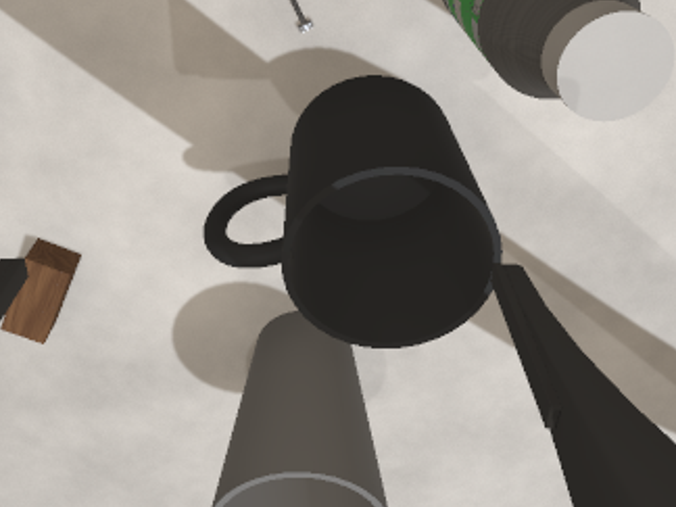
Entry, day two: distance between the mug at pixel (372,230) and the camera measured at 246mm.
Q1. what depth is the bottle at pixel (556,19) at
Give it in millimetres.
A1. 130mm.

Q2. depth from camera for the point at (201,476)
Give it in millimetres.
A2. 339mm.

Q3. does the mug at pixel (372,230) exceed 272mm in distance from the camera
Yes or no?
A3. No.

